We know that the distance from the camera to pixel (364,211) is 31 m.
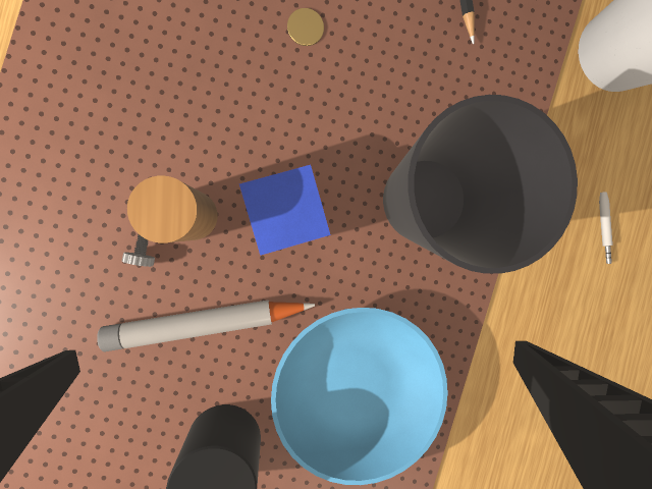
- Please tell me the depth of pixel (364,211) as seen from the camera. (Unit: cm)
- I think there's been a mix-up: it looks like 30.8 cm, not 31 m.
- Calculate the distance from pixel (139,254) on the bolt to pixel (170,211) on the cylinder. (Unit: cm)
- ~7.8 cm
